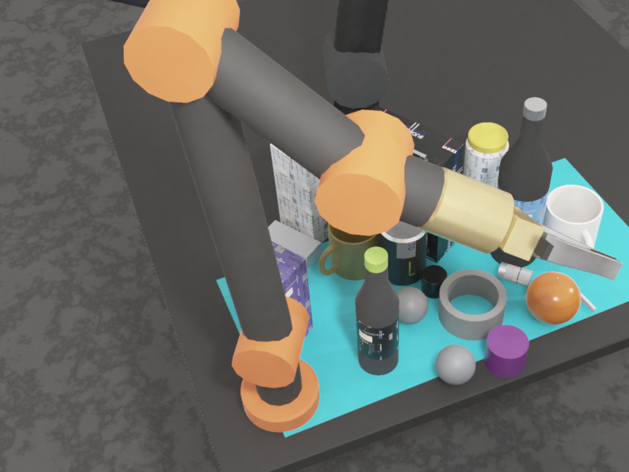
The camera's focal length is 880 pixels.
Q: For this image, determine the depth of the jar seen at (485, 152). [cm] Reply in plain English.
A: In camera coordinates, the jar seen at (485, 152) has a depth of 139.4cm.
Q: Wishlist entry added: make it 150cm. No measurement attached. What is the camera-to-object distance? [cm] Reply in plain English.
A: The camera depth at the jar seen at (485, 152) is 139.4cm.
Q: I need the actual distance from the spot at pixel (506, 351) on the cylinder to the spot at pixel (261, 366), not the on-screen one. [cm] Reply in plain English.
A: The vector from the spot at pixel (506, 351) on the cylinder to the spot at pixel (261, 366) has a length of 35.6cm.
